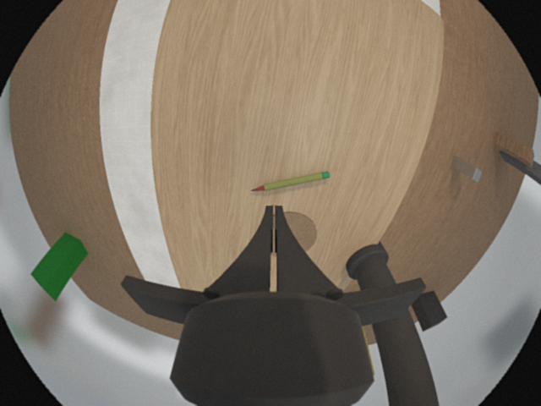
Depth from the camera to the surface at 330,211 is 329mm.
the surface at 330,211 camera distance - 329mm
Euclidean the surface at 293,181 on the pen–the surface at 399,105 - 234mm
